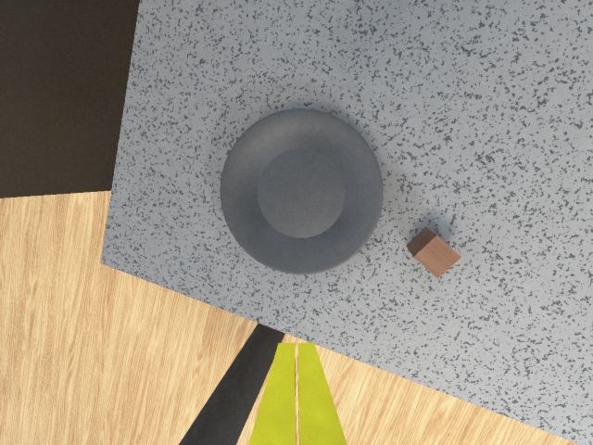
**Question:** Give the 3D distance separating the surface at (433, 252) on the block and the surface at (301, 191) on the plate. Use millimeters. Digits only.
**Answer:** 136

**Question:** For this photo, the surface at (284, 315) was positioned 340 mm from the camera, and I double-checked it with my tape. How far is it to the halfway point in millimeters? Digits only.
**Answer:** 170

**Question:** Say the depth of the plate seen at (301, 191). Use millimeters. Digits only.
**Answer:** 310

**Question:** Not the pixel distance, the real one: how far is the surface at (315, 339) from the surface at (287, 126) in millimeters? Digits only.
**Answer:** 232

